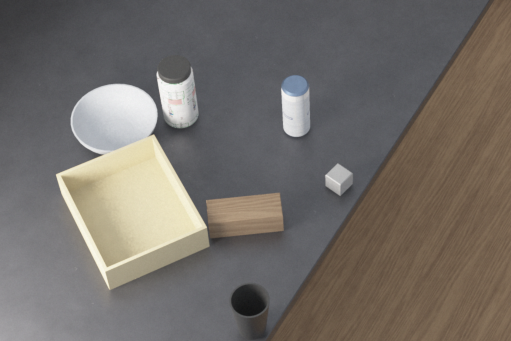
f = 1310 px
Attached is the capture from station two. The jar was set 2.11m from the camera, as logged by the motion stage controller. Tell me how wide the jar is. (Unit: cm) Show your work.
Depth = 211.0 cm (given)
Endpoints: (160, 94), (194, 88)
Size in the image = √((194 - 160)² + (94 - 88)²) = 35 px
Real size = depth · size in the image / focal length = 211.0 · 35 / 1310 = 5.6 cm
